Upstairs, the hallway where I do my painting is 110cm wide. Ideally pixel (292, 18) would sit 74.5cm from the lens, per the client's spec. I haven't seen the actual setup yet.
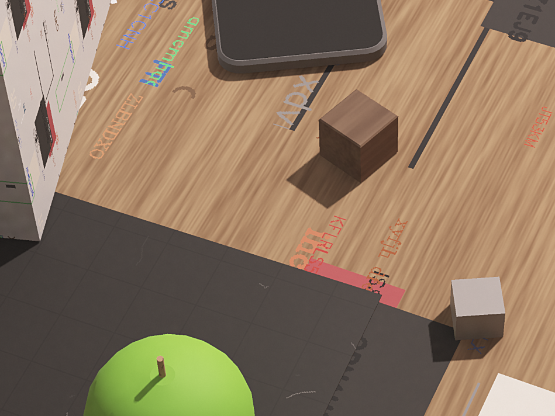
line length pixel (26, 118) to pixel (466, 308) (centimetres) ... 18.9
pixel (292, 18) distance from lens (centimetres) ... 84.3
